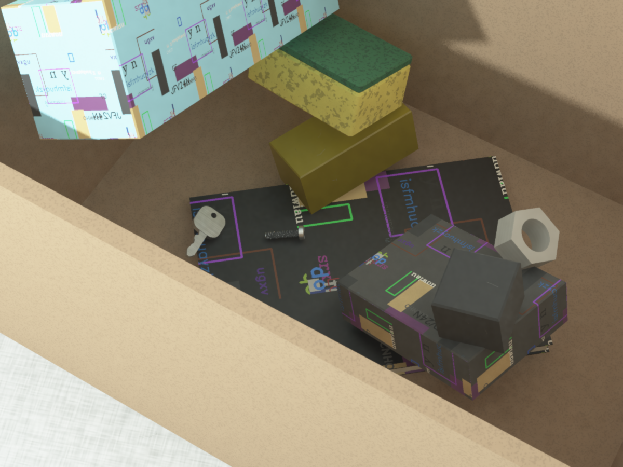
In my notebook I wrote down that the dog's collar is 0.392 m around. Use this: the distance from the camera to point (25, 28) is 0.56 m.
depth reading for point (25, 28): 0.56 m
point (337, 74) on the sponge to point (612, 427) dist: 0.274 m
